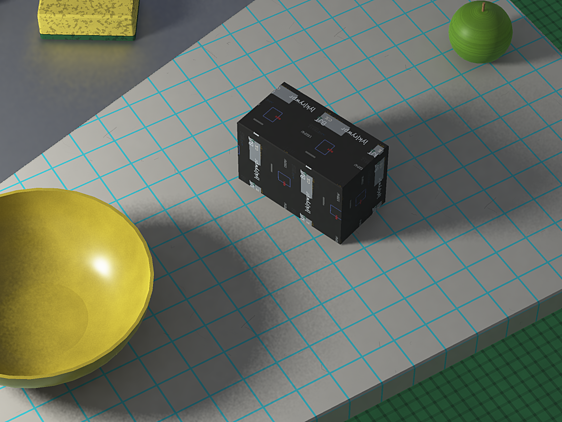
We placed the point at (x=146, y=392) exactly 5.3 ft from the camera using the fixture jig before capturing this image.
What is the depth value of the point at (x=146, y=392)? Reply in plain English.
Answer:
The distance from the camera to the point at (x=146, y=392) is 5.3 ft.
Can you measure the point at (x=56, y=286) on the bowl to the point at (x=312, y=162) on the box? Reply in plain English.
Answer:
In the real scene, the point at (x=56, y=286) on the bowl and the point at (x=312, y=162) on the box are separated by 0.9 ft, point to point.
